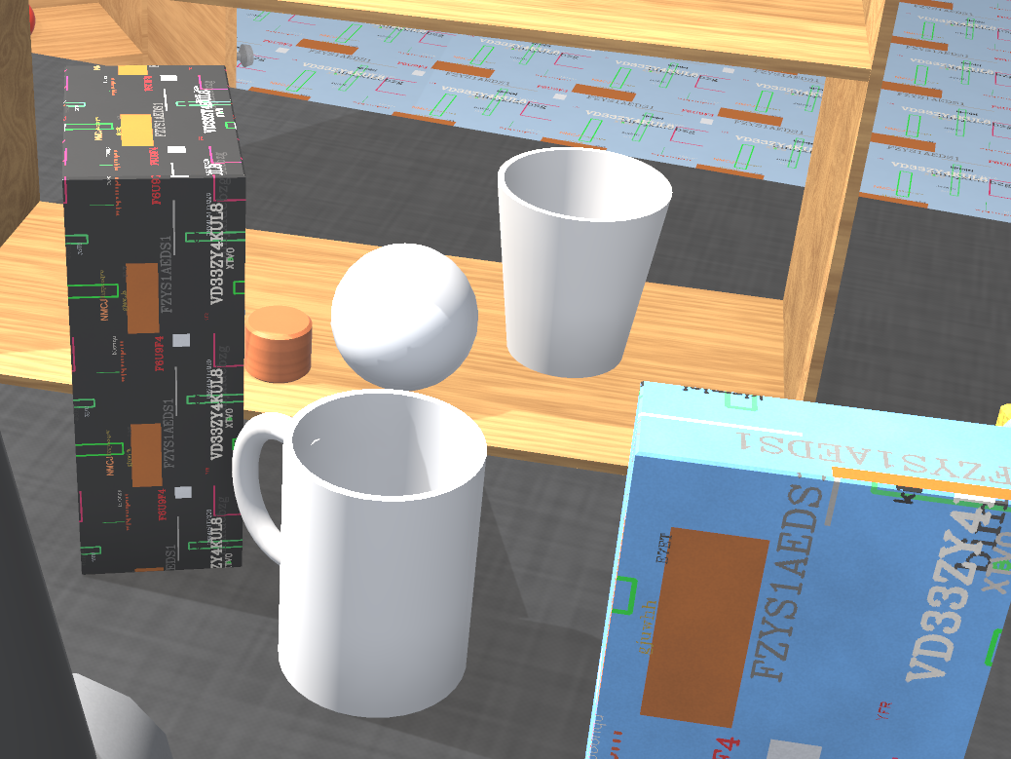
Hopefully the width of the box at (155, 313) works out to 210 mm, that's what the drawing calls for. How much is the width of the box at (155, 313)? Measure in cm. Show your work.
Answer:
Distance ≈ 63.0 cm
Endpoints: (69, 320), (243, 320)
Size in pixels = 243 - 69 = 174 px
Focal length ≈ 1760 px
True size = distance × size in pixels / focal length = 63.0 × 174 / 1760 = 6.2 cm
